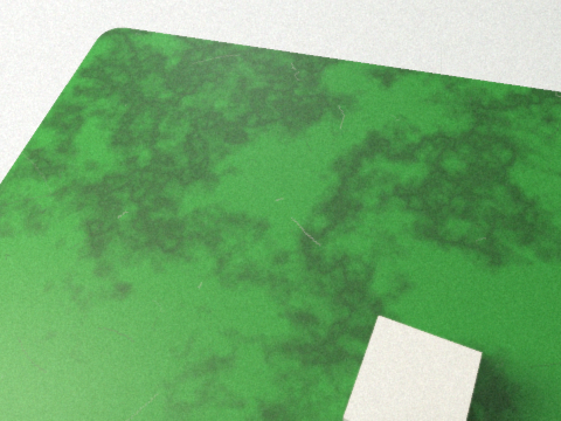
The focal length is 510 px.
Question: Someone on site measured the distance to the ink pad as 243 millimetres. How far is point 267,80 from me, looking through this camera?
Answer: 281 millimetres

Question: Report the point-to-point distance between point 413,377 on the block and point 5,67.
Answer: 288 millimetres

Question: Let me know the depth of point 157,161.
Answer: 260 millimetres

